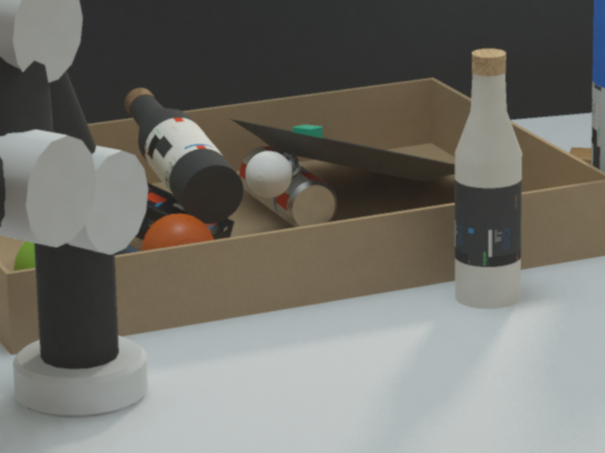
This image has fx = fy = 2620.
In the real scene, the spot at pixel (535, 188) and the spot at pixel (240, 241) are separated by 0.4 metres, point to point.
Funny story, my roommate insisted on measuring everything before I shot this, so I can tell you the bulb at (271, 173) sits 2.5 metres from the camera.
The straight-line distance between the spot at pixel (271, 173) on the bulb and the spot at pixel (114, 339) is 0.4 metres.
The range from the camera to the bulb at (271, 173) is 2.5 metres.
